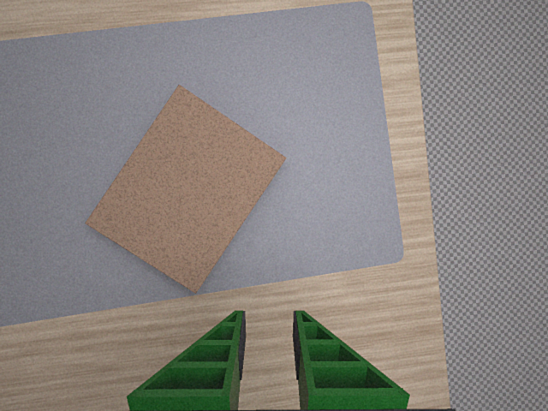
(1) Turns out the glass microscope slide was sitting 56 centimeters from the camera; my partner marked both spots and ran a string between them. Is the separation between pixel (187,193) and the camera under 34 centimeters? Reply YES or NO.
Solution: YES.
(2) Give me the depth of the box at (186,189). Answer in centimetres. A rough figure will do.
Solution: 26 centimeters.
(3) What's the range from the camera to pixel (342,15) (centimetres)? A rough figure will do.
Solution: 29 centimeters.
